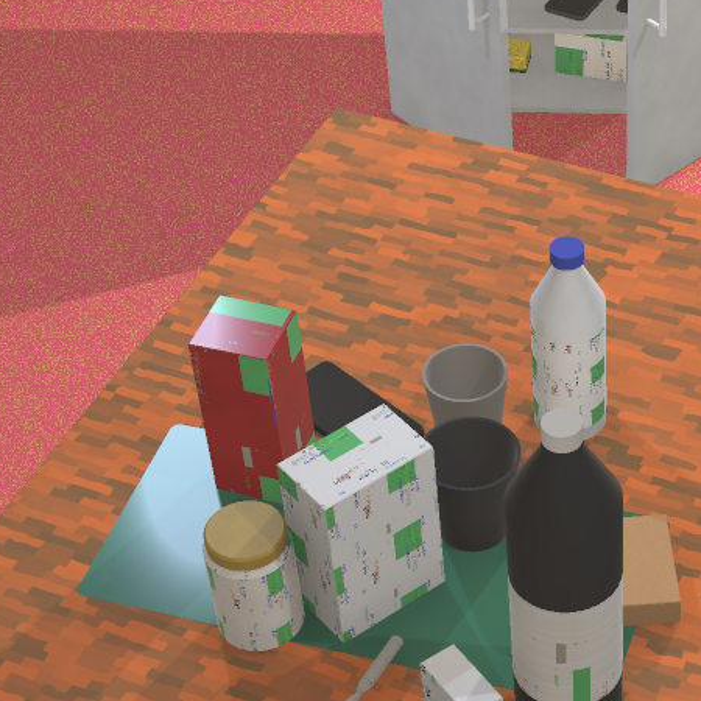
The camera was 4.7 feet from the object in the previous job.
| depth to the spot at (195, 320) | 6.8 feet |
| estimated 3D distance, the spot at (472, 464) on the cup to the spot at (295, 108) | 6 feet |
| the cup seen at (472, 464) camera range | 6 feet |
